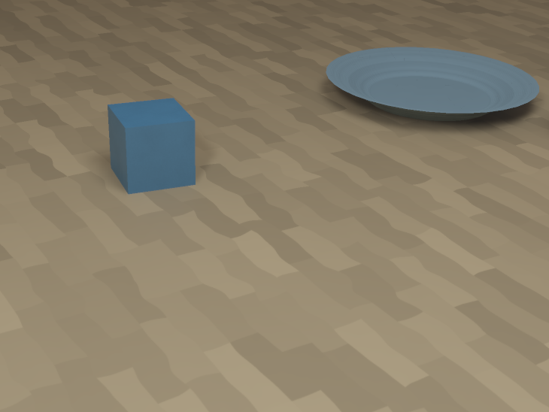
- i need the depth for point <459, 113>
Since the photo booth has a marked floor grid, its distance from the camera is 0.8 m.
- 0.8 m.
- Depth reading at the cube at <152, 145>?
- 0.672 m.
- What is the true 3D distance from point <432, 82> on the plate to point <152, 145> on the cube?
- 0.378 m.
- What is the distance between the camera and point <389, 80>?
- 0.94 m.
